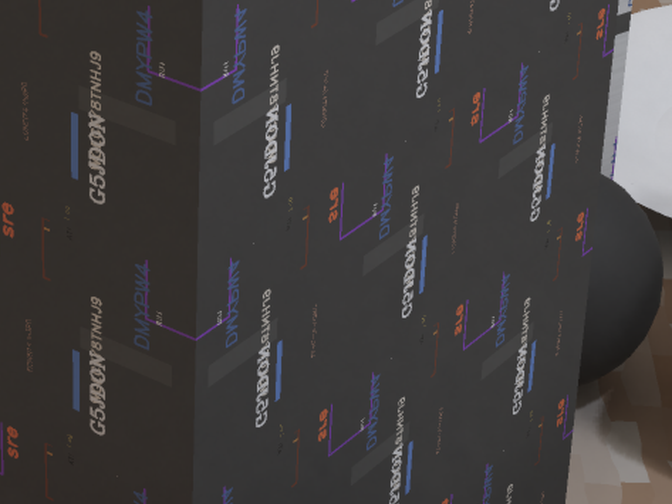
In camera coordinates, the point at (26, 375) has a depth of 56.8 cm.
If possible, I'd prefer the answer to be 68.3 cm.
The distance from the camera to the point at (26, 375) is 56.8 cm.
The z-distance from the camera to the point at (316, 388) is 58.2 cm.
